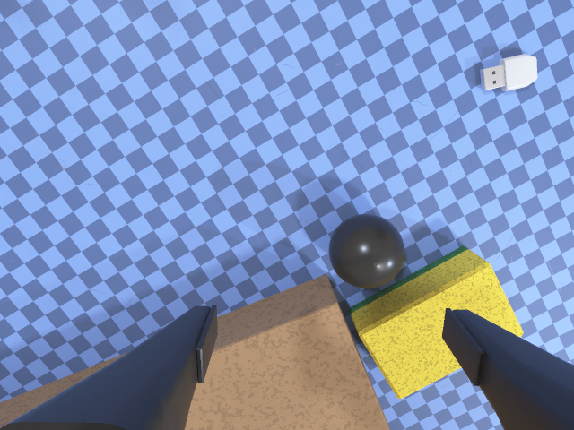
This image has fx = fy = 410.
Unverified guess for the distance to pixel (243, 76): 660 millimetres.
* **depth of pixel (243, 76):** 233 millimetres
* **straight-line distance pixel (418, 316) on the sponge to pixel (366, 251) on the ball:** 58 millimetres
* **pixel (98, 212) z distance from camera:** 249 millimetres
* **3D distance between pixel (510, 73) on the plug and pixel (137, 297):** 265 millimetres
